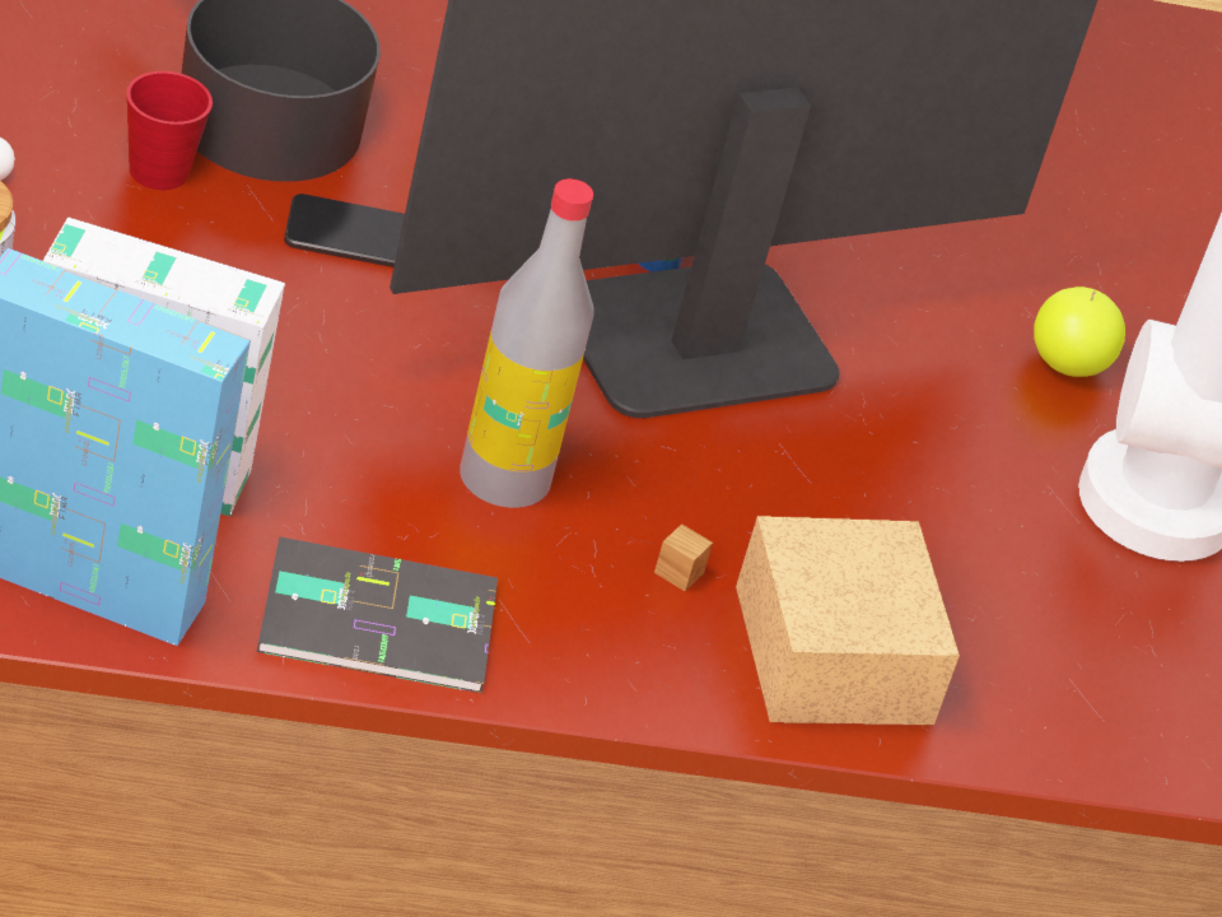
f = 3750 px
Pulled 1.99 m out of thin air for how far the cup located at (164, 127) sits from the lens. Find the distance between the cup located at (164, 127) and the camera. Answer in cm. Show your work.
True size ≈ 10.1 cm
Edges: (169, 71), (169, 189)
Size in pixels = 189 - 71 = 118 px
Depth = focal length × true size / size in pixels = 3750 × 10.1 / 118 = 321.0 cm
